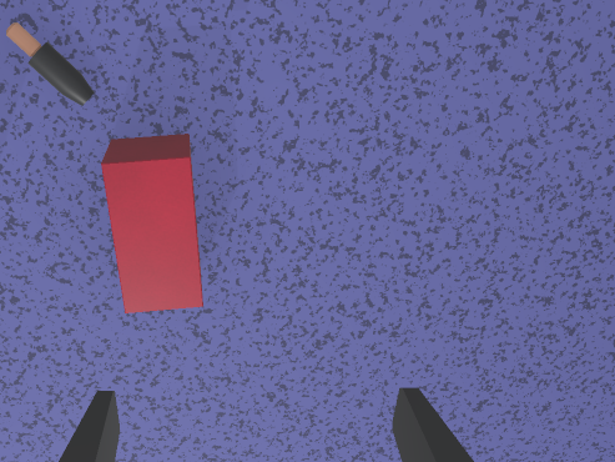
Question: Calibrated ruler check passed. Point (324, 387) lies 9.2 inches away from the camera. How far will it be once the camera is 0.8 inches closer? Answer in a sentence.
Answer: Going by the figure you gave, it's 8.4 inches.

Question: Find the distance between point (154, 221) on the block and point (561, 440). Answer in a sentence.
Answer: I get 8.8 inches.

